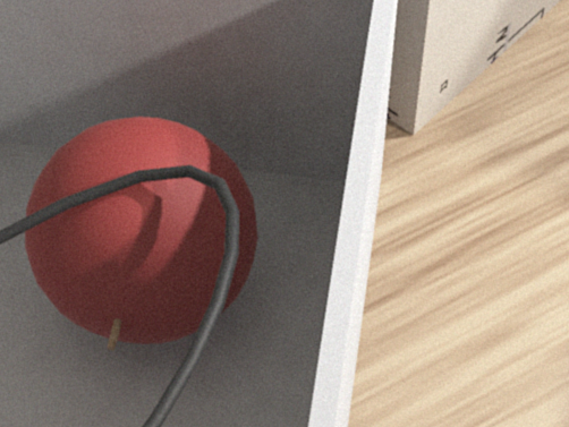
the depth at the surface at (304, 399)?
Approx. 17.5 in
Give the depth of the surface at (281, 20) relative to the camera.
Approx. 17.1 in
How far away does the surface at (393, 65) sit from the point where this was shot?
Approx. 19.5 in
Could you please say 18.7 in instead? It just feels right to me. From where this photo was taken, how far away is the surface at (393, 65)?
Approx. 19.5 in
